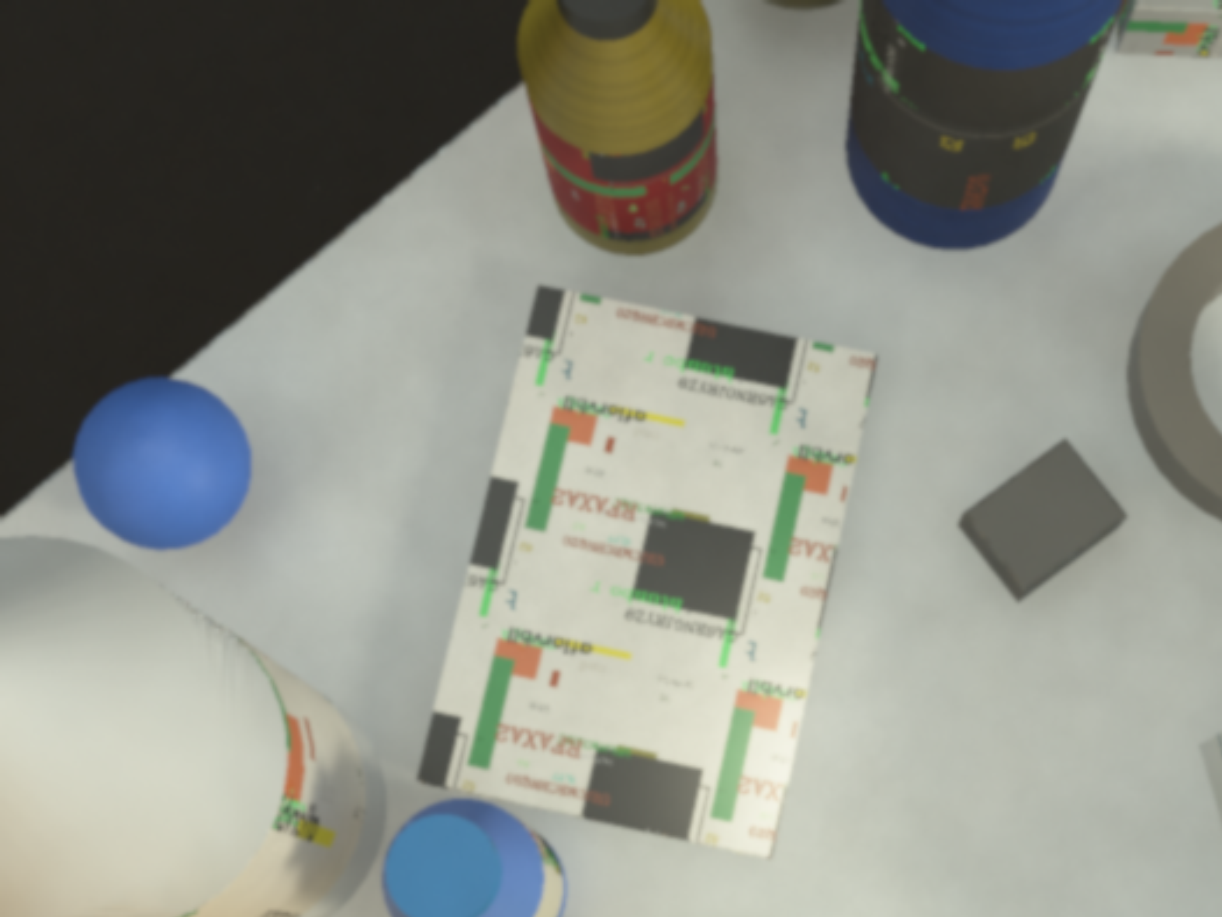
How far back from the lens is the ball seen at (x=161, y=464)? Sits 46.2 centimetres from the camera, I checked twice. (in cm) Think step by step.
Distance from the camera ≈ 46.2 cm, as given
So the depth is 46.2 cm.
